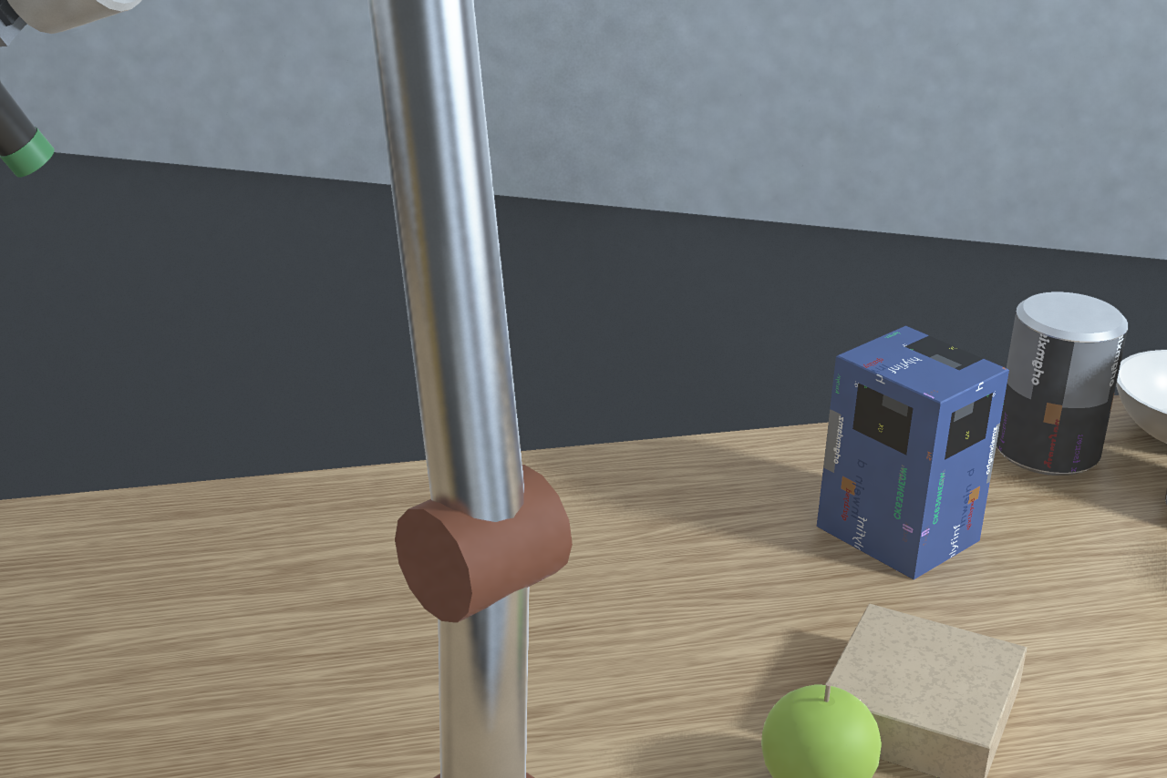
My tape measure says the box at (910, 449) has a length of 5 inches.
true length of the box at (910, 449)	5 inches
